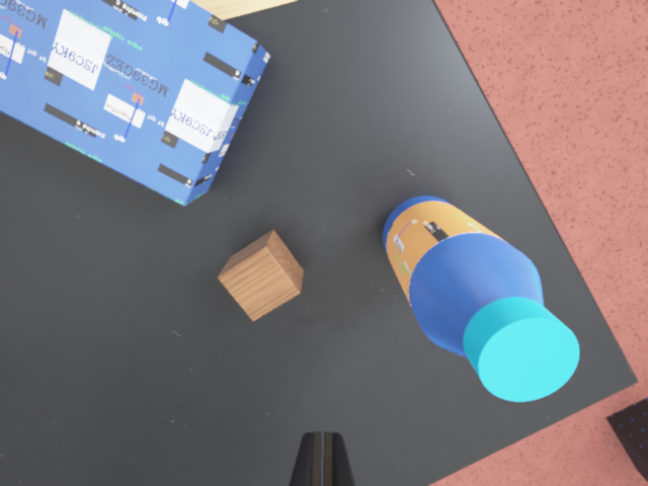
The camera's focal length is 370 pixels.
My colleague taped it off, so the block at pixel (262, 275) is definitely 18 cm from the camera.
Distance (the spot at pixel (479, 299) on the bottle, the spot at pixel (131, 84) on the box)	15.2 cm
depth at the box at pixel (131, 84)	14.6 cm
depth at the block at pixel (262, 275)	18 cm
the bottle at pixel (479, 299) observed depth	11 cm
